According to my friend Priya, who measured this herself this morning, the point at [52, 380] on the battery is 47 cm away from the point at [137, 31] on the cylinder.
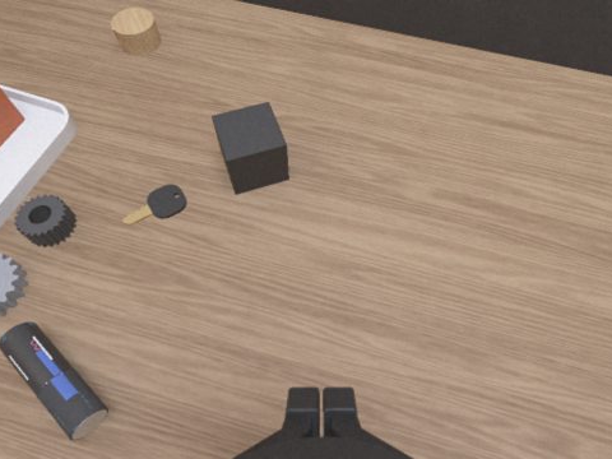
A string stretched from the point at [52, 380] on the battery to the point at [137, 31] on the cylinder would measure 47 cm.
